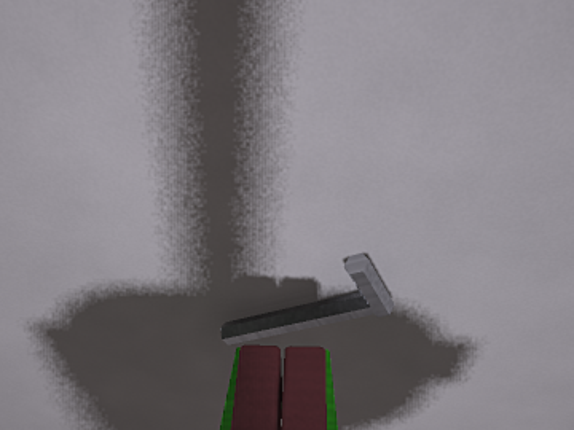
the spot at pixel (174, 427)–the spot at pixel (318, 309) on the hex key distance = 103 millimetres
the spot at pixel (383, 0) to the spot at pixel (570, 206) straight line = 61 millimetres
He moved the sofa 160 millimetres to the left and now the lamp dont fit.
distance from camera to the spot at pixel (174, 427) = 205 millimetres
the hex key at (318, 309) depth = 137 millimetres
